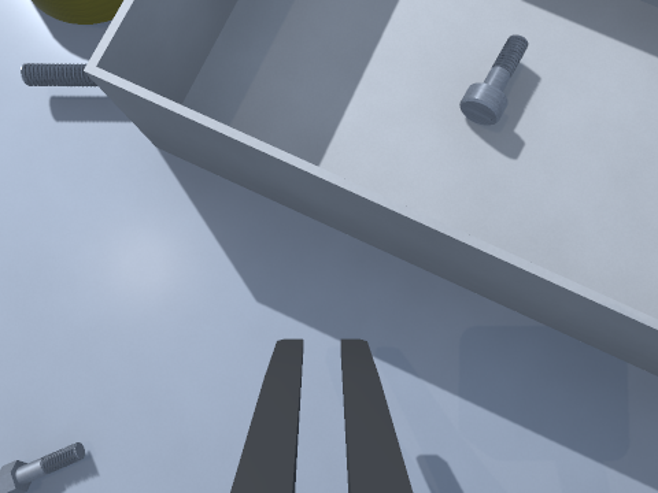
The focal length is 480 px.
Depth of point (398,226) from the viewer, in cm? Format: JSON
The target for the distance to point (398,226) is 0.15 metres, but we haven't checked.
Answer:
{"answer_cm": 13.2}
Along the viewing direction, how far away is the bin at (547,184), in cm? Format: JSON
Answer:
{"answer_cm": 17.7}
